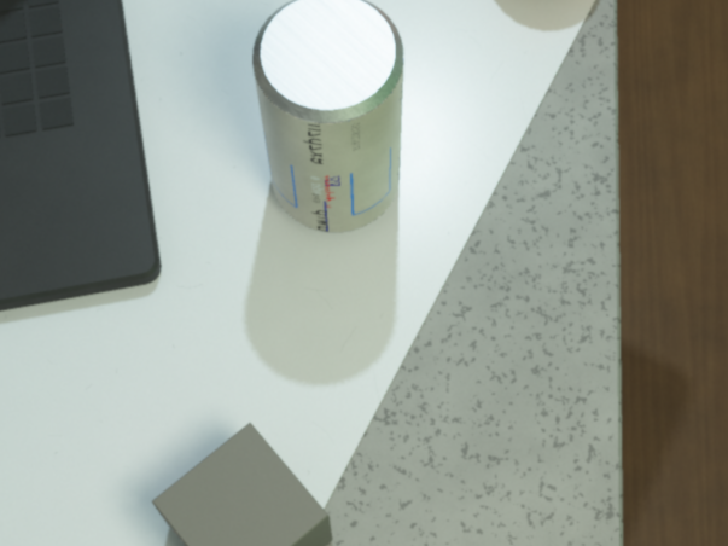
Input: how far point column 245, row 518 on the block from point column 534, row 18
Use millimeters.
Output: 322 mm.
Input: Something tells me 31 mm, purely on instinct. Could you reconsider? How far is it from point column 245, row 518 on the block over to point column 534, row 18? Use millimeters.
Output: 322 mm.
